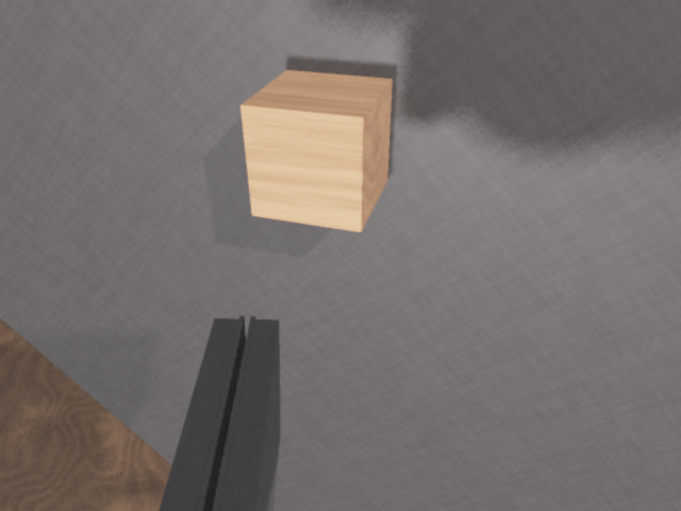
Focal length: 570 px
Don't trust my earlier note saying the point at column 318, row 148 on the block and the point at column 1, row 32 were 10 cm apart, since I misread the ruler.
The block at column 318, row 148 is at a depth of 15 cm.
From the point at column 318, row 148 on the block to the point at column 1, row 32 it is 13 cm.
